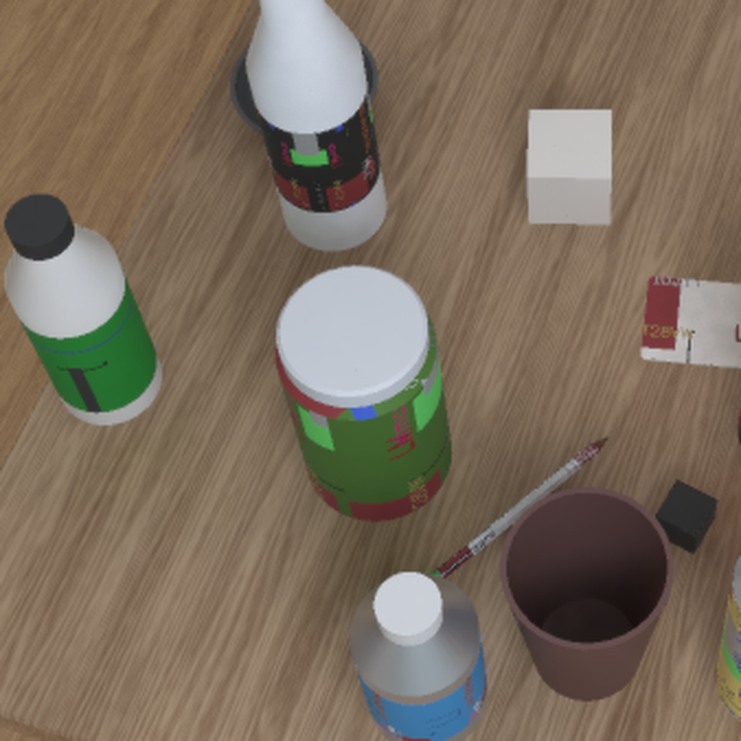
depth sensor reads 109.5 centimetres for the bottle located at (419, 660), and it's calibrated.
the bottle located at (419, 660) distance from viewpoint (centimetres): 109.5
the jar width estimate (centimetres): 9.6
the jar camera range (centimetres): 112.6
